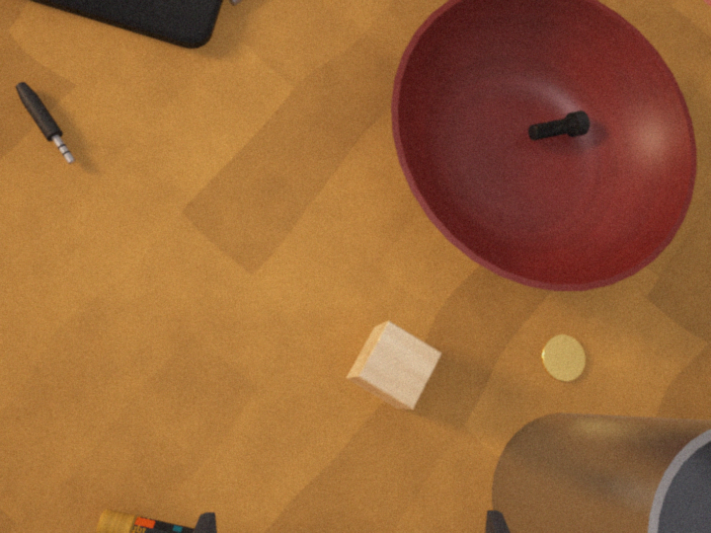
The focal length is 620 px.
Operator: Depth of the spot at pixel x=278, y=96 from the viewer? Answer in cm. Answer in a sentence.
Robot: Its depth is about 29.5 cm.
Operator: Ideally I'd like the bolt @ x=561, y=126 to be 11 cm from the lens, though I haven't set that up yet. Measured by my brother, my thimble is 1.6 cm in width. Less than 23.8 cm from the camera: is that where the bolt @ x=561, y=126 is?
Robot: No
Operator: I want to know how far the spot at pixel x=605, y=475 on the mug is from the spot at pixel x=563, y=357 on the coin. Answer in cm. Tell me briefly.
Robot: 9.6 cm or so.
